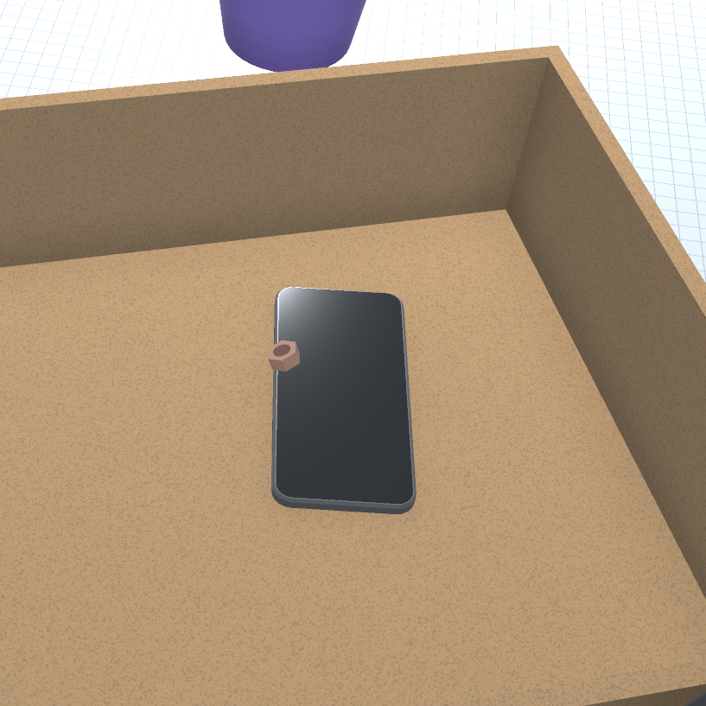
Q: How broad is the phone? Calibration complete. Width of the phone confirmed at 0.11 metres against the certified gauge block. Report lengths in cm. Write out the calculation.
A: True size ≈ 11.0 cm (from the question)
So the width is 11.0 cm.
